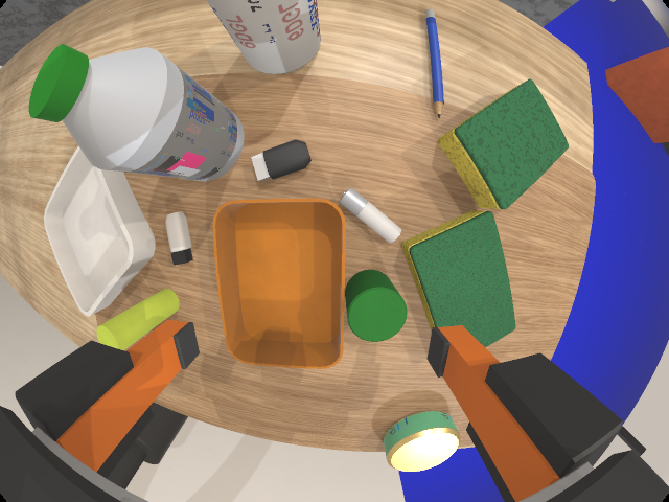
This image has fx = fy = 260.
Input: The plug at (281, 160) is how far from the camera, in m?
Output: 0.174 m.
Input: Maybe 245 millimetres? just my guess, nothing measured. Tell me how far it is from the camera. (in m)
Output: 0.174 m.
